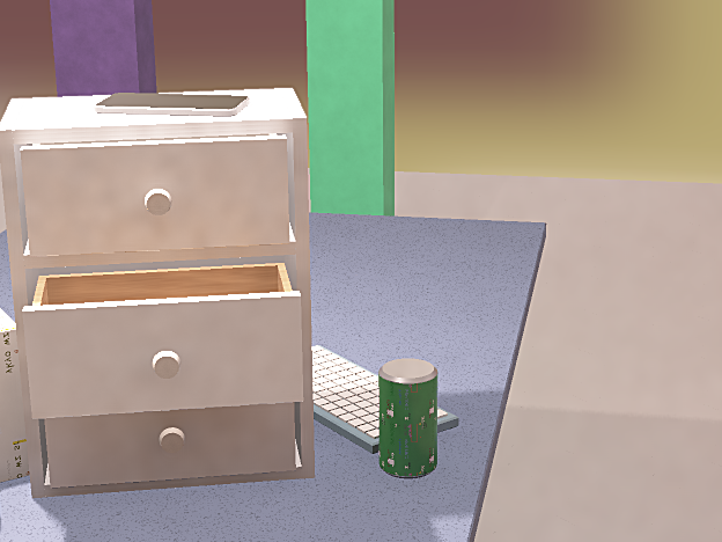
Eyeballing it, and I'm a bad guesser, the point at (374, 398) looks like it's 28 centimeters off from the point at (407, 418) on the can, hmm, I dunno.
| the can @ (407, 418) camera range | 157 centimeters |
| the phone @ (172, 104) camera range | 150 centimeters |
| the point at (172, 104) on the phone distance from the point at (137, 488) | 42 centimeters |
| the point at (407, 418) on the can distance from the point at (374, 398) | 20 centimeters |
